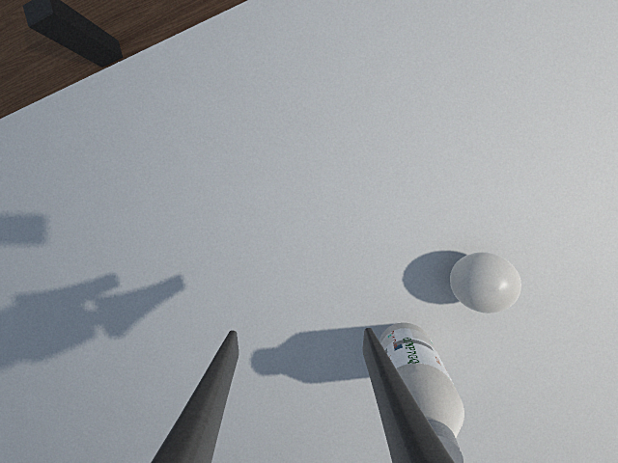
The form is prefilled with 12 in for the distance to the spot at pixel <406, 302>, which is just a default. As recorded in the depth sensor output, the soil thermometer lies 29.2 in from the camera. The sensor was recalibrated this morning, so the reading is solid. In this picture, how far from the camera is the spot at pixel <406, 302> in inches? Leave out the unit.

11.9

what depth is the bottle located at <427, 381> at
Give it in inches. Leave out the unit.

8

